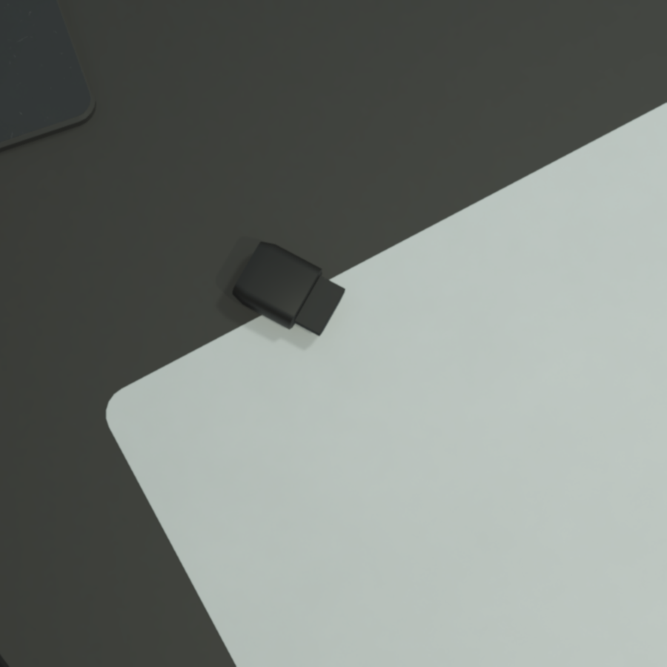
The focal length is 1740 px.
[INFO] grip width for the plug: 3 centimetres
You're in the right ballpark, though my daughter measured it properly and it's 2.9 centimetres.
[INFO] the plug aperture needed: 2.9 centimetres
